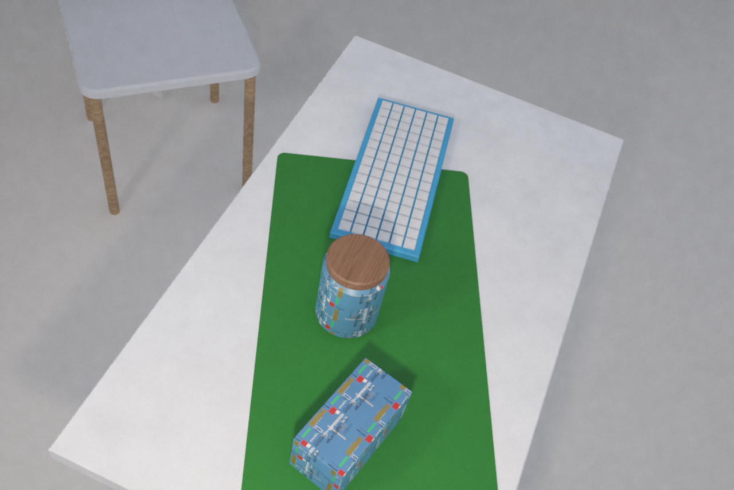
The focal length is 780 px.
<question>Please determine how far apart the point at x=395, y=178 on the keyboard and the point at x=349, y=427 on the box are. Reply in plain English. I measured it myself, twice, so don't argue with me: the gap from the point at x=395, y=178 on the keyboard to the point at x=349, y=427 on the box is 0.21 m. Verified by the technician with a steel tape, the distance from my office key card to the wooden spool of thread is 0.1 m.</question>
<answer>I get 0.21 m.</answer>
